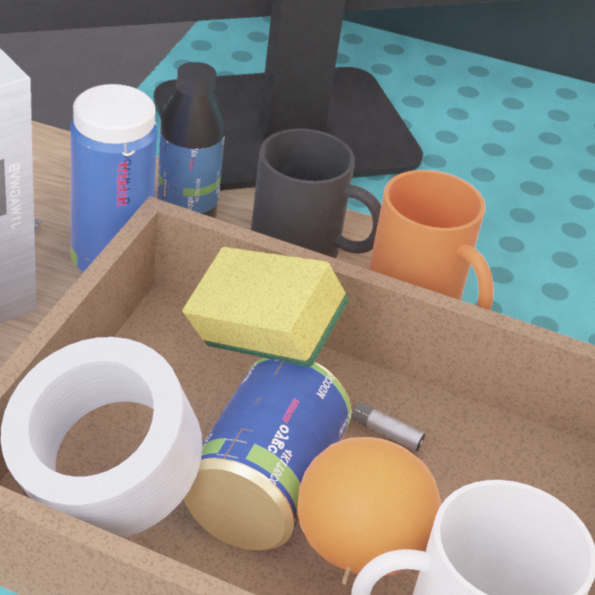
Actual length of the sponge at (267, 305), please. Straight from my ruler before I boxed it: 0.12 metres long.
0.12 metres
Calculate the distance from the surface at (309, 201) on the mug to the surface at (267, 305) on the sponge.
0.225 metres
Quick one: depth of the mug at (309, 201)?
1.172 metres
